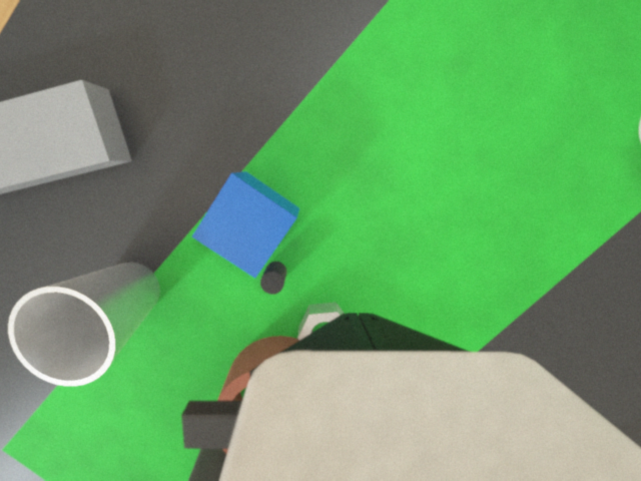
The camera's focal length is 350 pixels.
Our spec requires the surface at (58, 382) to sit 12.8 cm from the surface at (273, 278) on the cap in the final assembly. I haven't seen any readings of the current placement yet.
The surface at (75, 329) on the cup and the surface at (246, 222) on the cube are 15.1 cm apart.
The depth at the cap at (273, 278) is 25.6 cm.
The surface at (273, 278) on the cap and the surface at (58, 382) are 15 cm apart.
